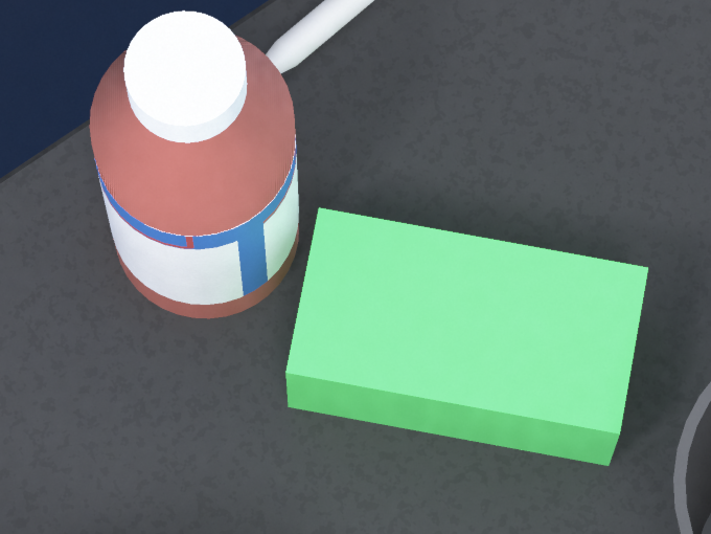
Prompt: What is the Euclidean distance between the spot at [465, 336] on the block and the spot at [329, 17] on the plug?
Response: 11.4 centimetres

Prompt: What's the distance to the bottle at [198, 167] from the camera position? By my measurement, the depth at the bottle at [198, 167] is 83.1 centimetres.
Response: That's given as 83.1 centimetres.

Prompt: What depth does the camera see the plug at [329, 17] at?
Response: It's 95.2 centimetres away.

